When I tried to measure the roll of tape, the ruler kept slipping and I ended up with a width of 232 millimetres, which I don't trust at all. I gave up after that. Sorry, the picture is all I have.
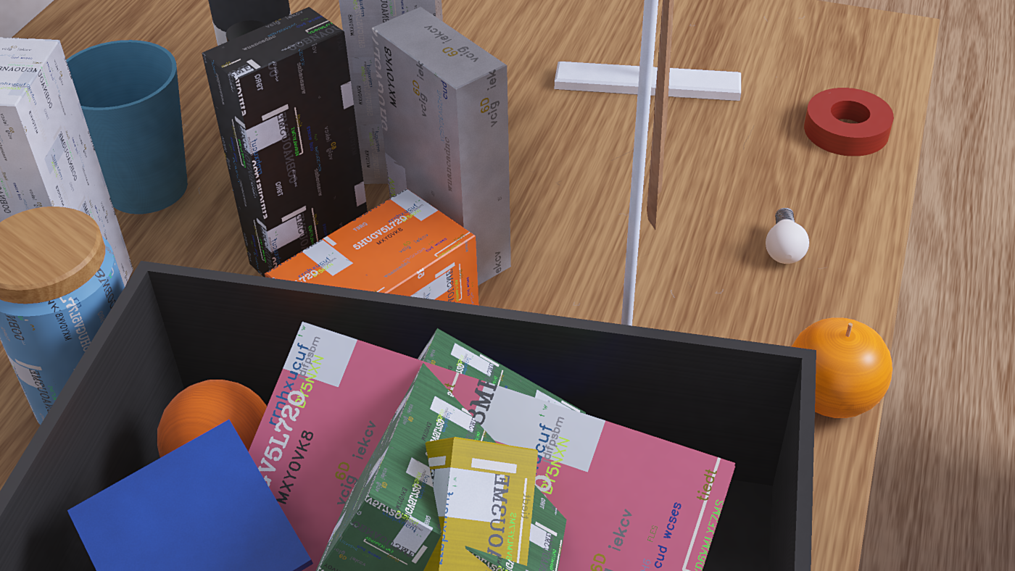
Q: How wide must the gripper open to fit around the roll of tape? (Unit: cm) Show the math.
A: Distance from the camera ≈ 98.1 cm
Endpoints: (806, 113), (890, 130)
Apparent size = √((890 - 806)² + (130 - 113)²) = 86 px
Focal length ≈ 1200 px
True size = distance from the camera × apparent size / focal length = 98.1 × 86 / 1200 = 7.0 cm
